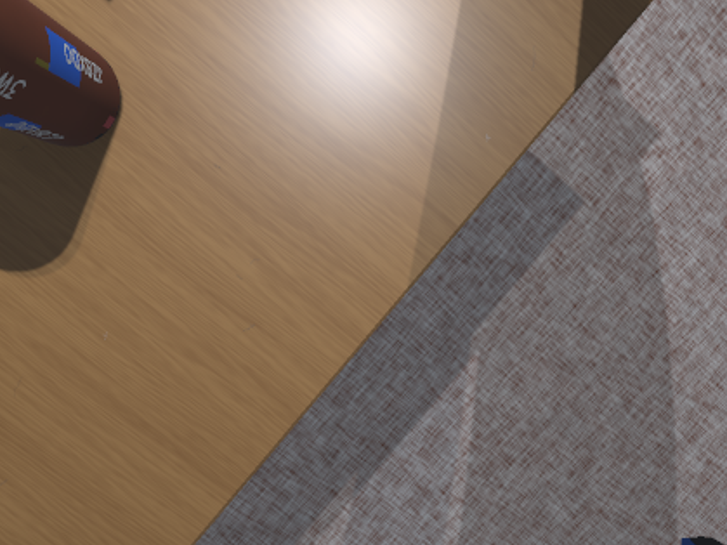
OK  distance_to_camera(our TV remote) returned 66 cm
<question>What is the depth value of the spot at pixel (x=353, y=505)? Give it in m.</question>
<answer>1.155 m</answer>
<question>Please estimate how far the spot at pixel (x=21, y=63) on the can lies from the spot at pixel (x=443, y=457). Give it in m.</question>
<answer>1.08 m</answer>
